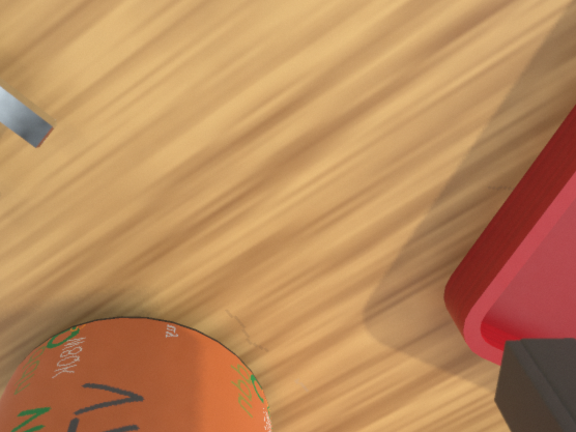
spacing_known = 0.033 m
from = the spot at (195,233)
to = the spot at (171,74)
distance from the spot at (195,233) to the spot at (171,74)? 0.033 m
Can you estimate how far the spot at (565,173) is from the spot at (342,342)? approx. 0.057 m
